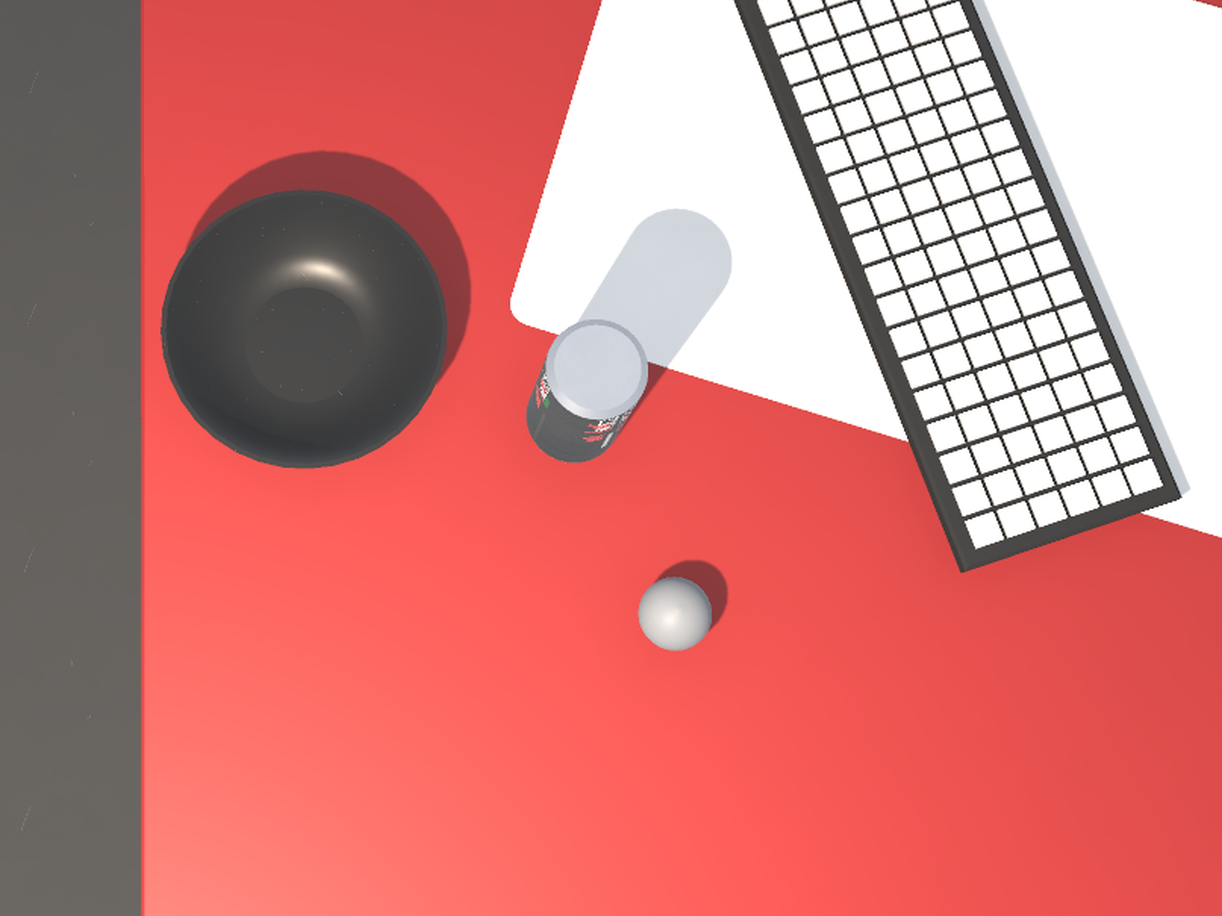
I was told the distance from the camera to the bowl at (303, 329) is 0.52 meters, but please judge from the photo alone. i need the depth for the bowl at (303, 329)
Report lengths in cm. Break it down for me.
Physical size ≈ 15.8 cm
Endpoints: (204, 428), (403, 229)
Size in the image = √((403 − 204)² + (428 − 229)²) = 281 px
Focal length ≈ 2490 px
Depth = focal length × physical size / size in the image = 2490 × 15.8 / 281 = 140.0 cm
